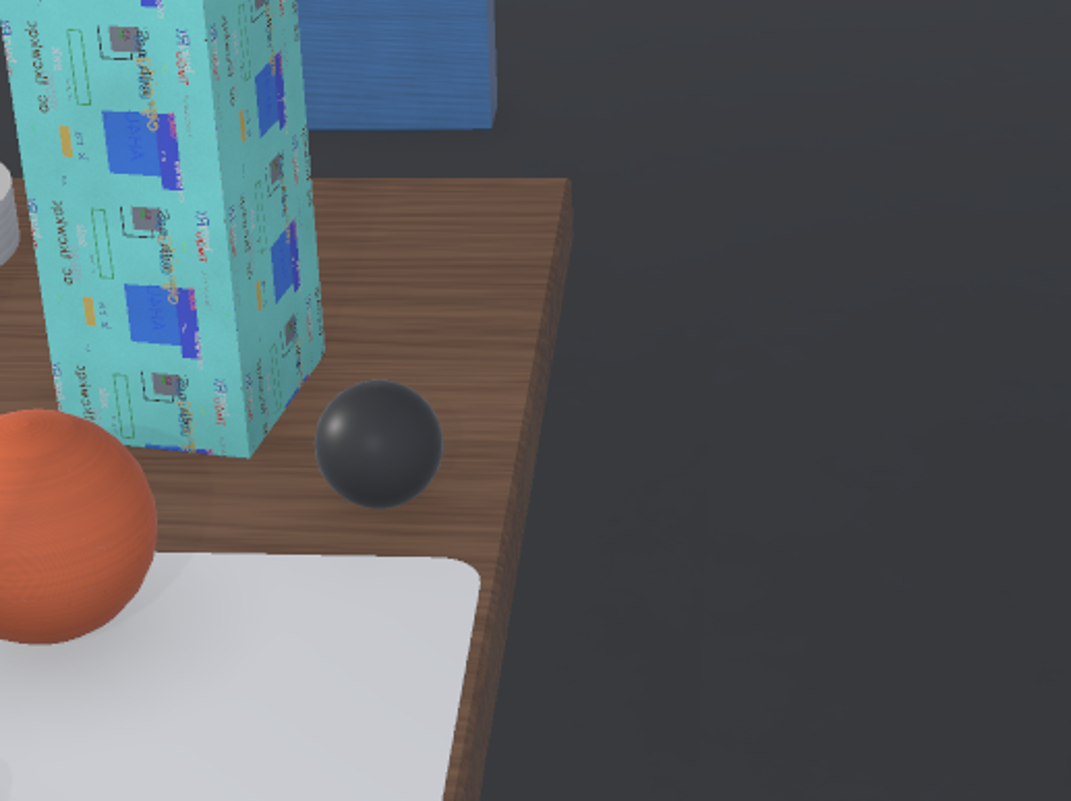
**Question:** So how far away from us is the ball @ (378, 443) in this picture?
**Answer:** 70.1 cm

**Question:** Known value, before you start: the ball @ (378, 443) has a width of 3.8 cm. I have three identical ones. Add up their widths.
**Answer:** 11.4 cm

